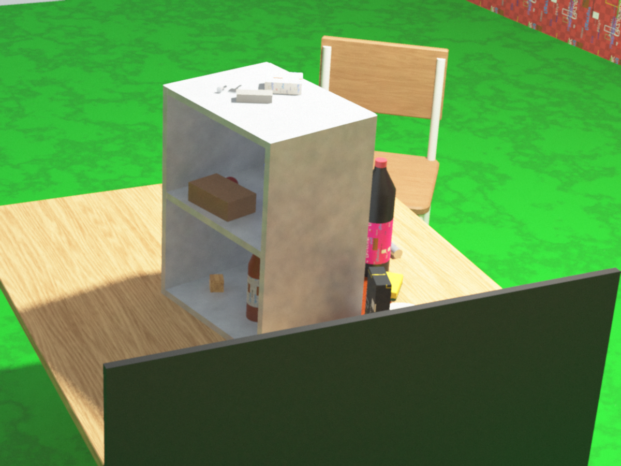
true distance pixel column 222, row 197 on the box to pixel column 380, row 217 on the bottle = 0.49 m
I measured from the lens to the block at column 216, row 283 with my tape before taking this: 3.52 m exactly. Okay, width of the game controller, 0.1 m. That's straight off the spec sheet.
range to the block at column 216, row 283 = 3.52 m
